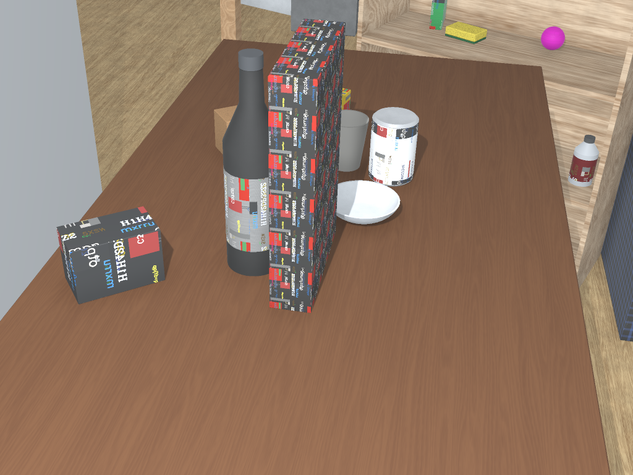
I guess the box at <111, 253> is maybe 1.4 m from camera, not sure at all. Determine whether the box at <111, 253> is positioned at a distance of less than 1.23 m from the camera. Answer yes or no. yes
